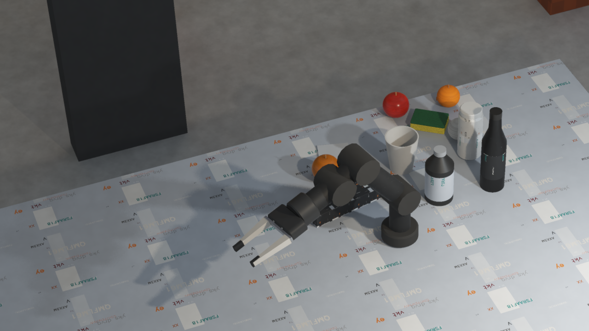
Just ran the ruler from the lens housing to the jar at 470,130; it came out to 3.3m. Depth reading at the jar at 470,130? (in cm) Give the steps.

Depth = 330.0 cm (as stated)
No estimate is needed, so the answer is 330.0 cm.
